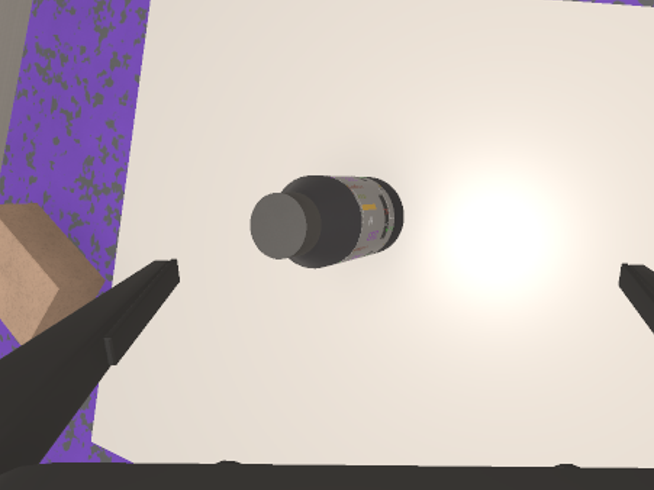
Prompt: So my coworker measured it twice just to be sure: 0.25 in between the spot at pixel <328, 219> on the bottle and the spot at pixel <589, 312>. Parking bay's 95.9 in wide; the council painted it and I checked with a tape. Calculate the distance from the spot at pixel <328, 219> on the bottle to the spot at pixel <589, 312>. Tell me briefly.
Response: 0.25 in can't be right. It looks like about 5.7 in.

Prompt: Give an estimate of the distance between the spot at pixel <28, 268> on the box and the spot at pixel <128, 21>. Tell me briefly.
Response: Around 7.5 in, point to point.

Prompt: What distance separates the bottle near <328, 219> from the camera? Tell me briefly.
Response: Looks like 10.5 in.

